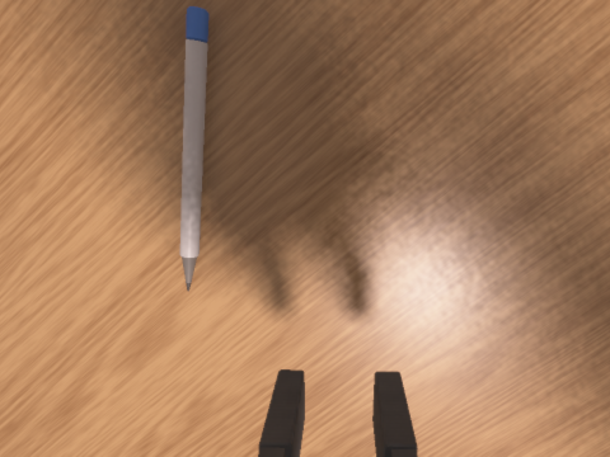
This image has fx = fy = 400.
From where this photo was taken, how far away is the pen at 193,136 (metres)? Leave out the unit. 0.185
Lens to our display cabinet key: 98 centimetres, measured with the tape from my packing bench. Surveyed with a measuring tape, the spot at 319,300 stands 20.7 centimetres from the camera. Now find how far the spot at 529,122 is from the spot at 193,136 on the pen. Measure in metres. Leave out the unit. 0.15
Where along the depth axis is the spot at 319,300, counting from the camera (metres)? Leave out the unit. 0.207
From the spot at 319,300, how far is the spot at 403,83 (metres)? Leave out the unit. 0.112
